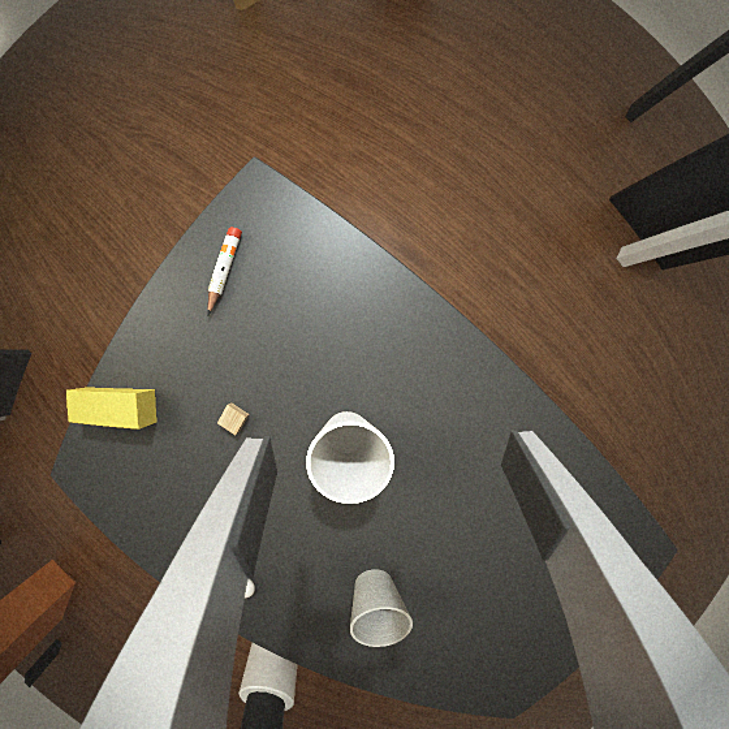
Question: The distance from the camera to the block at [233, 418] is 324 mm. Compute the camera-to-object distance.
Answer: 324 mm

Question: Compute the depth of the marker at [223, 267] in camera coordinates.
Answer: 318 mm

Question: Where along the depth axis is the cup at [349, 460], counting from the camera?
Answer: 327 mm

